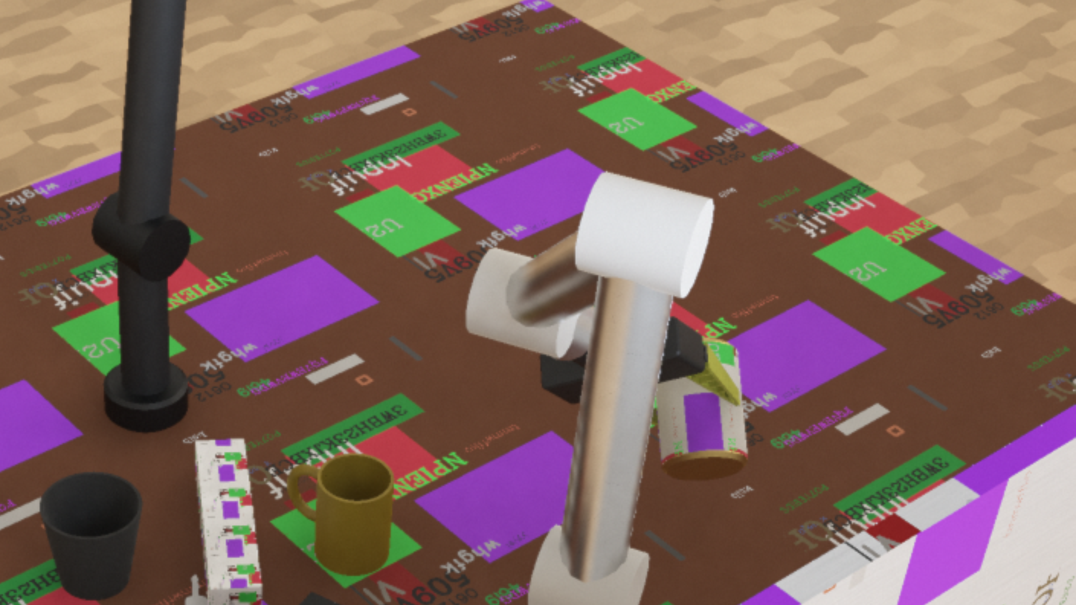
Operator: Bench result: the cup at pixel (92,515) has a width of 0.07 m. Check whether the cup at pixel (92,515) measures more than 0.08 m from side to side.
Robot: nope
